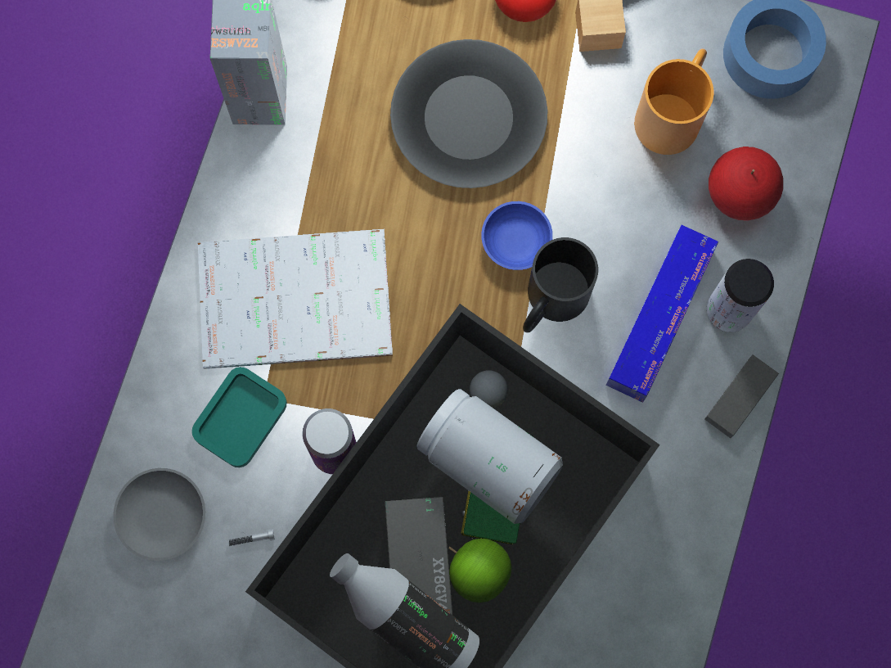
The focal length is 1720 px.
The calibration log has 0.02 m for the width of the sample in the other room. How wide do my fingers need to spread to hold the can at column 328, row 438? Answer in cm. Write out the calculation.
Depth ≈ 180.6 cm
Endpoints: (305, 422), (347, 453)
Size in the image = √((347 − 305)² + (453 − 422)²) = 52 px
Actual size = depth × size in the image / focal length = 180.6 × 52 / 1720 = 5.5 cm
